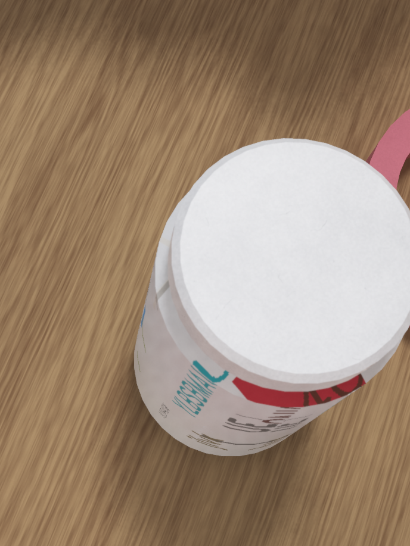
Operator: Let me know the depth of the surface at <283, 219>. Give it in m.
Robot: 0.252 metres.
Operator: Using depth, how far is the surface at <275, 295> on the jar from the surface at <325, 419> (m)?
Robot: 0.142 metres.
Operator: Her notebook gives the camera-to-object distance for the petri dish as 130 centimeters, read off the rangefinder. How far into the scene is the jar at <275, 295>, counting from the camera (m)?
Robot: 0.246 metres.
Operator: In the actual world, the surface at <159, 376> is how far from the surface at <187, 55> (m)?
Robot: 0.161 metres.
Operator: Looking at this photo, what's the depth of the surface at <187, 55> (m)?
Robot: 0.414 metres.
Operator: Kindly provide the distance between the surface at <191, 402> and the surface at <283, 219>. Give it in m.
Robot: 0.07 metres.
